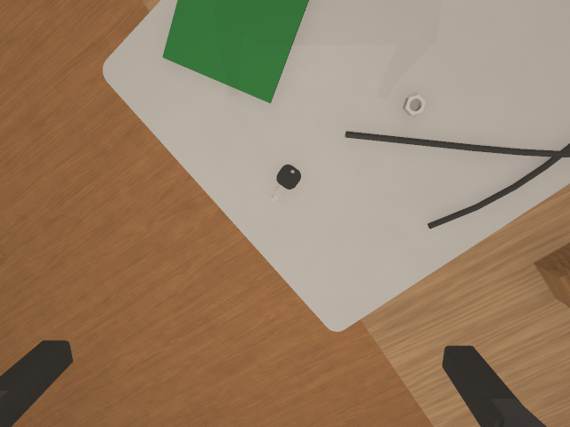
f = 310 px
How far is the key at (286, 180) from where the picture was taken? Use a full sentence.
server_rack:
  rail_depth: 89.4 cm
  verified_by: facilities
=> Measured from the camera, the key at (286, 180) is 31.2 cm away.
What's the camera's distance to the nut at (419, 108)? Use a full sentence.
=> The nut at (419, 108) sits 28.4 cm from the camera.
